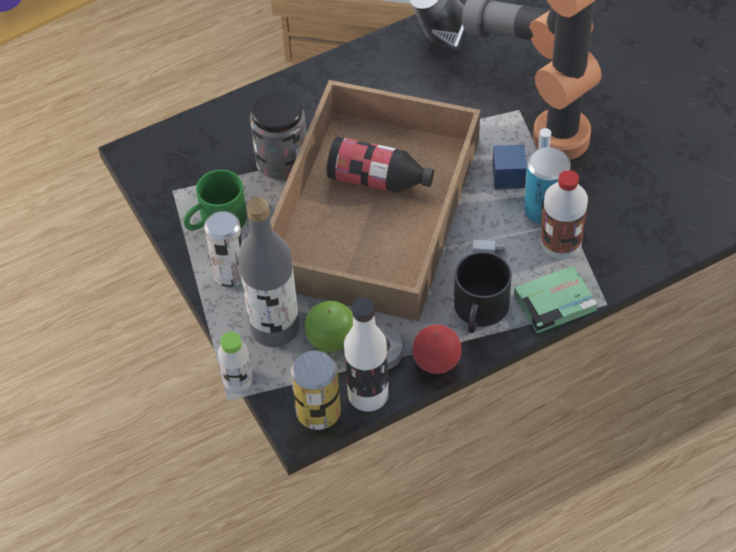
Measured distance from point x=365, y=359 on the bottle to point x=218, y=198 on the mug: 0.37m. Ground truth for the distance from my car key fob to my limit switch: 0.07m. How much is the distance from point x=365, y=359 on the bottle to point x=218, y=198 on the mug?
0.37m
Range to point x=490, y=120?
Approximately 1.97m
